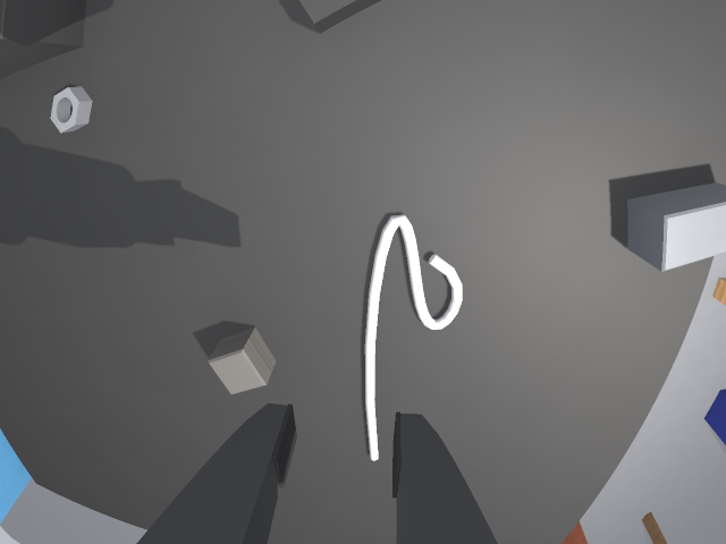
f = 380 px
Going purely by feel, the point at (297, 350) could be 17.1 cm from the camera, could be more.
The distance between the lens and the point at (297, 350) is 24.3 cm.
